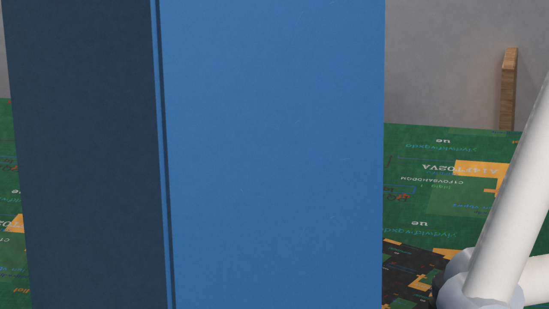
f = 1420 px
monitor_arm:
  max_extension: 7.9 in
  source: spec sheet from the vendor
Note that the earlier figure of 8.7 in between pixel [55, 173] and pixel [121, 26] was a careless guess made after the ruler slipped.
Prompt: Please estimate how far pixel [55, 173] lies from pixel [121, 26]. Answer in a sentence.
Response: The straight-line distance between pixel [55, 173] and pixel [121, 26] is 11.7 in.

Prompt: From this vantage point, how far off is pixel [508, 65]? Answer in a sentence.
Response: Pixel [508, 65] sits 149.3 in from the camera.

